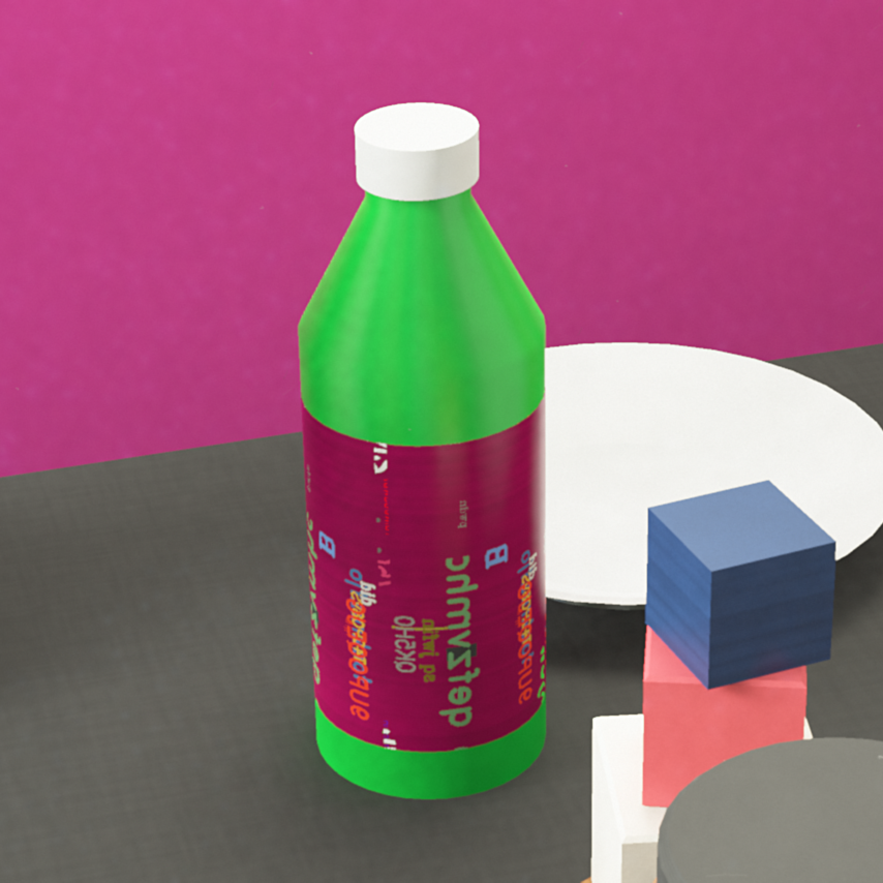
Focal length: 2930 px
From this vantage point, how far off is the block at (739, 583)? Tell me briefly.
Estimated at 58.1 centimetres.
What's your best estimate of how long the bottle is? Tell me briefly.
18.3 centimetres.
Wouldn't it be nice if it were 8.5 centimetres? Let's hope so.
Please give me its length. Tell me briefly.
Roughly 18.3 centimetres.
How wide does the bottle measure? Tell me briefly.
Close to 6.1 centimetres.
